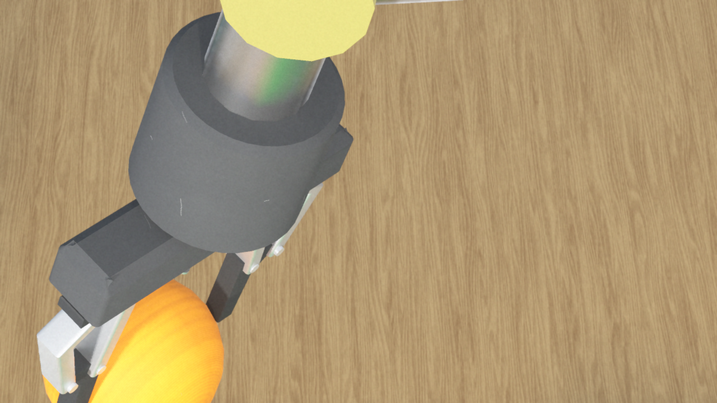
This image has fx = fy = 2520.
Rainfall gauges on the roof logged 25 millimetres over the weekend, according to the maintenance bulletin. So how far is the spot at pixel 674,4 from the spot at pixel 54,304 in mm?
886 millimetres
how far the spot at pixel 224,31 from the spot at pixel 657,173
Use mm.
2018 millimetres
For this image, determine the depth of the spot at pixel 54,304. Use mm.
2681 millimetres
